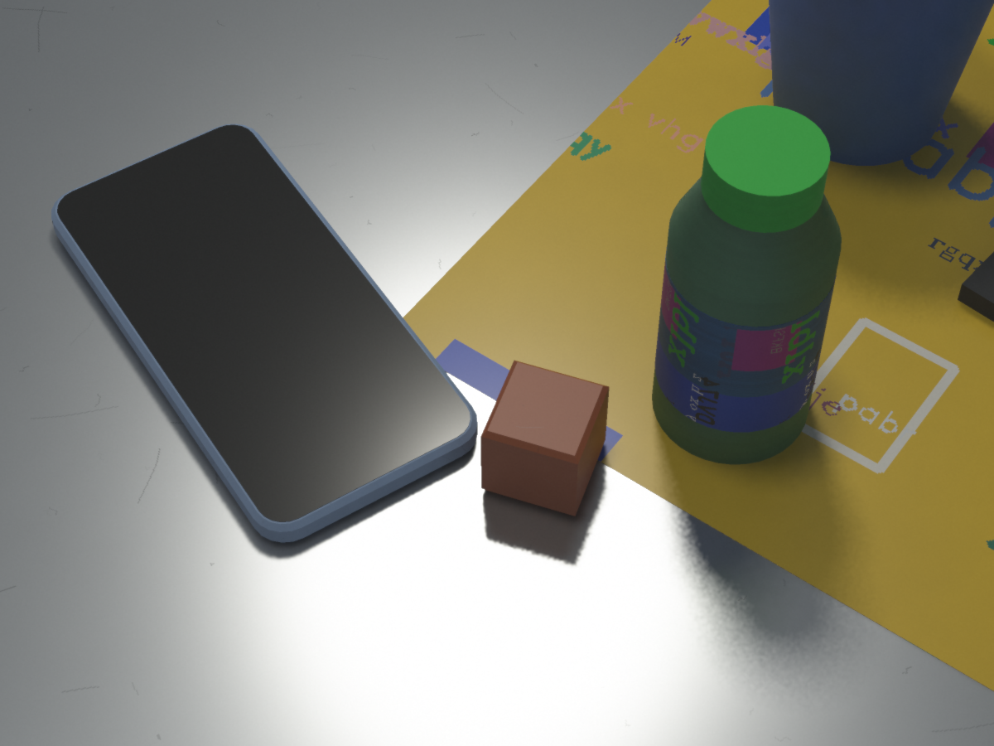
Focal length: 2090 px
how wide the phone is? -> 2.7 inches
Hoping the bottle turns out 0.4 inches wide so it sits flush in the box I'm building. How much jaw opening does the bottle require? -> 1.7 inches
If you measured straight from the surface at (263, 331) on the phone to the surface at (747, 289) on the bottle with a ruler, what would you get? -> 5.8 inches
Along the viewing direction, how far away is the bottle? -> 20.1 inches
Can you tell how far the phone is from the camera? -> 23 inches
